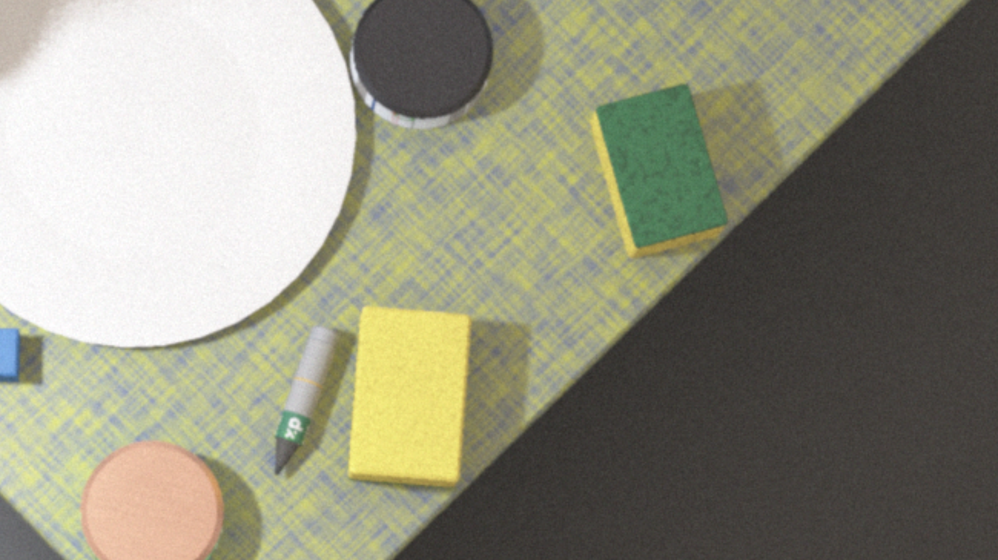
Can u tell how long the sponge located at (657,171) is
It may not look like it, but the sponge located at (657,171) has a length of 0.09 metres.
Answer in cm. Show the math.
Real span = 9.0 cm (your figure)
So the length is 9.0 cm.
